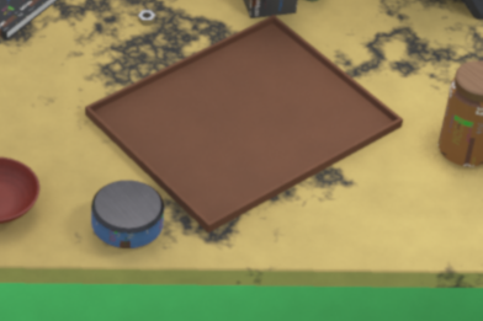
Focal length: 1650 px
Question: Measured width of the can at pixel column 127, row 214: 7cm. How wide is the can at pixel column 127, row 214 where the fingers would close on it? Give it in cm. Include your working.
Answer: Actual size ≈ 7.0 cm (from the question)
So the width is 7.0 cm.
